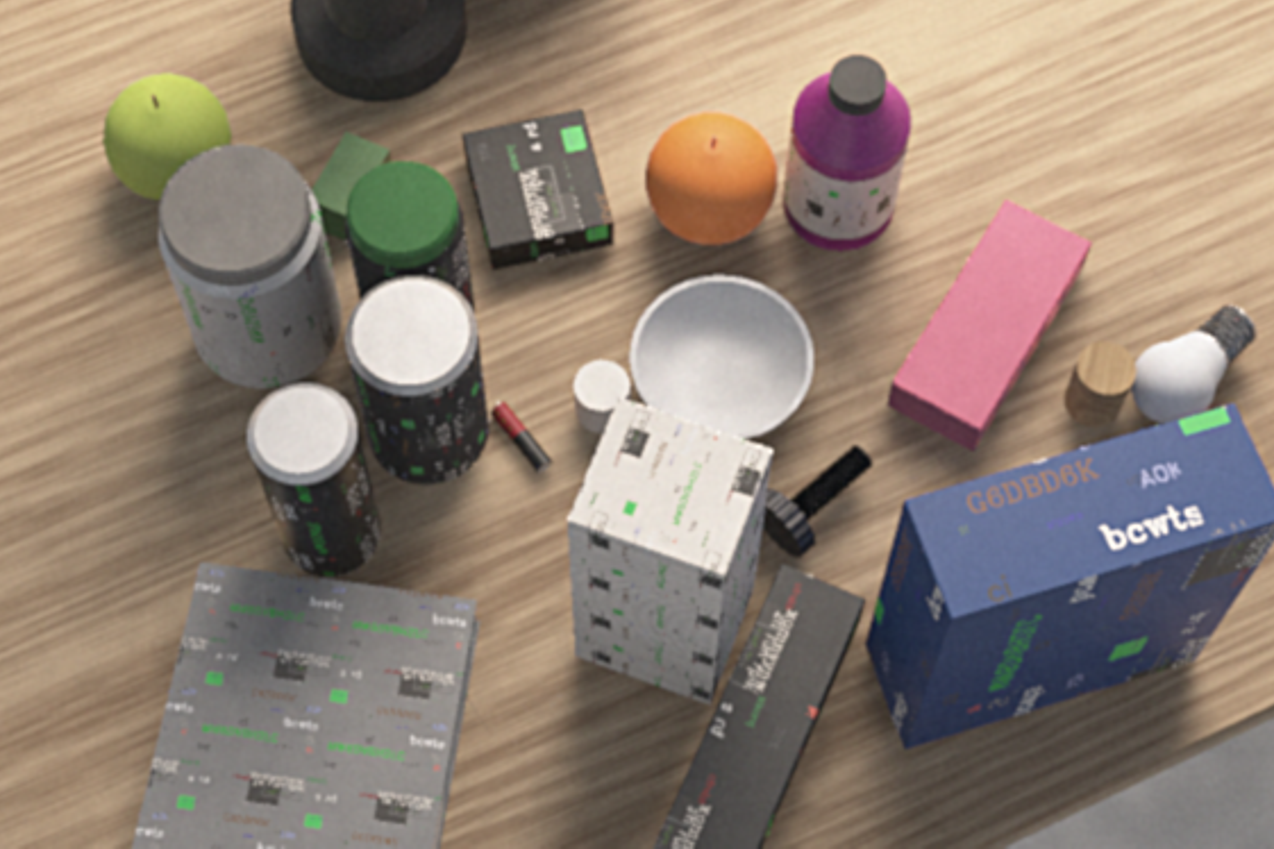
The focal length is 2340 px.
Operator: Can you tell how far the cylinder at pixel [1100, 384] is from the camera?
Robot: 122.9 centimeters
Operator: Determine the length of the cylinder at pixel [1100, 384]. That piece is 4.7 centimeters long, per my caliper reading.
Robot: 4.7 centimeters
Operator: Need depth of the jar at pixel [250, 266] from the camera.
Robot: 118 centimeters
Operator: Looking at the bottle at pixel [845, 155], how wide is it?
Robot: 6.1 centimeters
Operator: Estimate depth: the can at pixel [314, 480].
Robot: 112.8 centimeters
